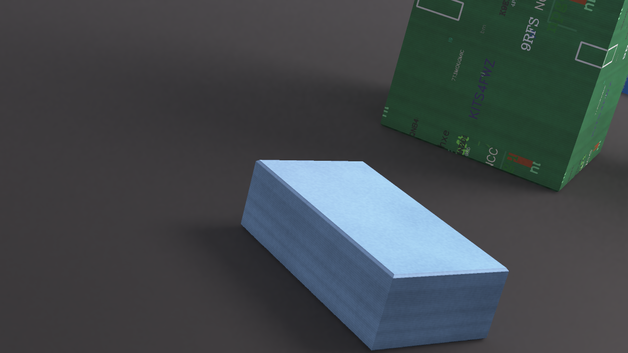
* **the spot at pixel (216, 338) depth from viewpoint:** 9 inches
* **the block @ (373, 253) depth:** 10 inches
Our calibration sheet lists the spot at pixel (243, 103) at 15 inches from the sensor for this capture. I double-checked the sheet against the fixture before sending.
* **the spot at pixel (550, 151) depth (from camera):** 15 inches
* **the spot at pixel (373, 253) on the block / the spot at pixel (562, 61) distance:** 6 inches
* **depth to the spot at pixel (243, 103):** 15 inches
